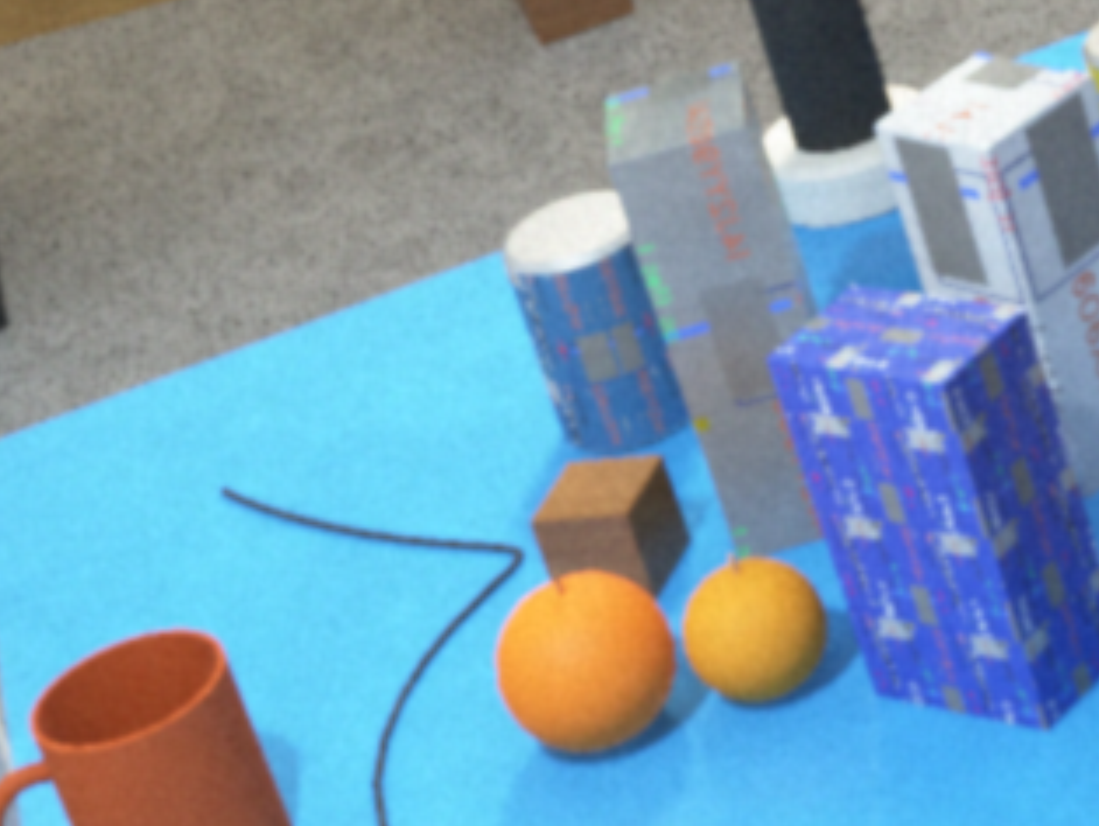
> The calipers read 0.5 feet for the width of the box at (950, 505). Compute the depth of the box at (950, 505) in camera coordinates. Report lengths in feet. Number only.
7.9
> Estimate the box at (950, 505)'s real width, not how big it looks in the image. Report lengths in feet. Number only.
0.5
